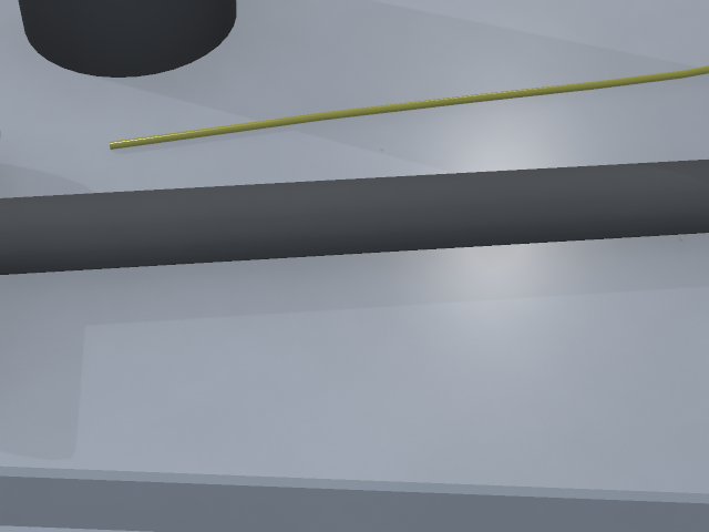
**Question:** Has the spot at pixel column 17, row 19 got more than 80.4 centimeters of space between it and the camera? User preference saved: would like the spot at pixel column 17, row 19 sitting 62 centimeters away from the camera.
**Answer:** No

